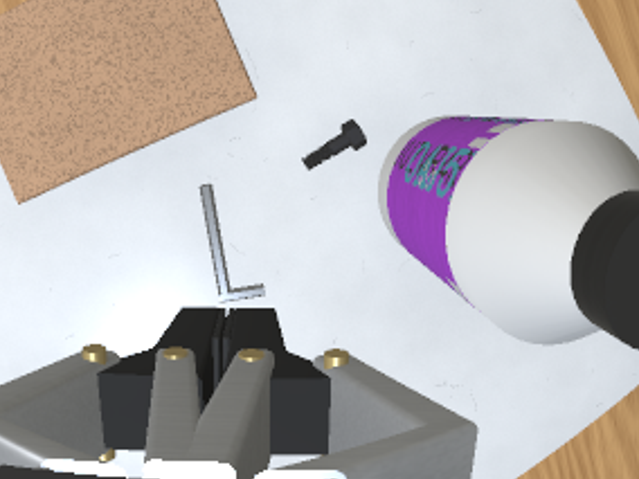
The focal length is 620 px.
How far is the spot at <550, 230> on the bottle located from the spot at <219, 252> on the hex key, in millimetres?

130mm

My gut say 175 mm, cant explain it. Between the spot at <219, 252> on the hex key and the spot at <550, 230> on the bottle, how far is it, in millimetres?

130mm

